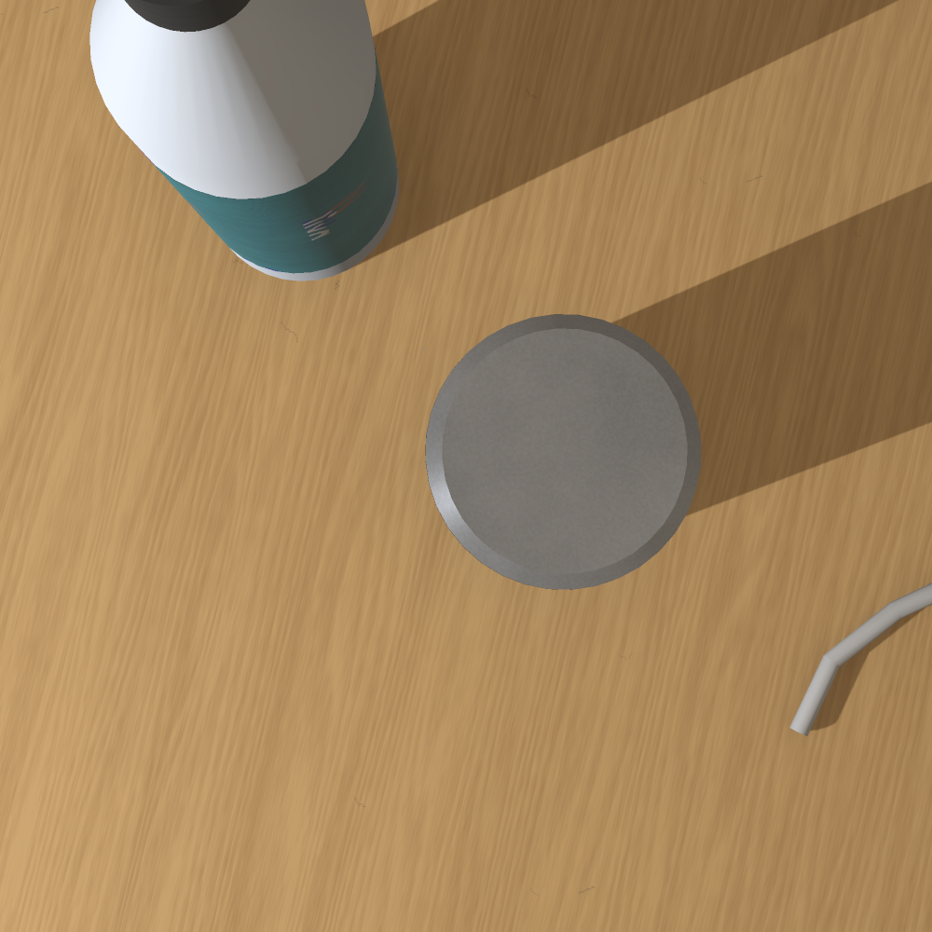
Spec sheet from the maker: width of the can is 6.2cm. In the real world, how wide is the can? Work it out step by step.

Actual size ≈ 6.2 cm (from the question)
Answer: 6.2 cm
